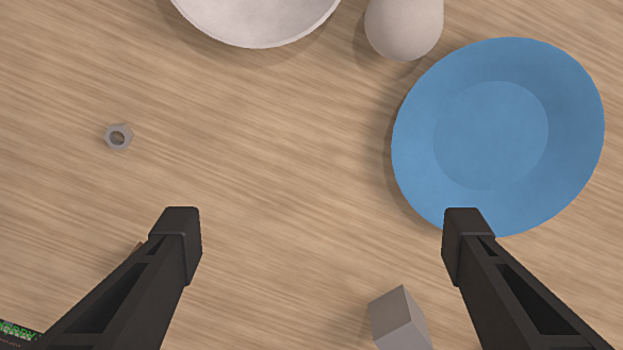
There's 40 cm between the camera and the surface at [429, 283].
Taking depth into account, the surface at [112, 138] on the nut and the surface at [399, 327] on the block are 23 cm apart.
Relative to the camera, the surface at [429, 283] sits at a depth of 40 cm.
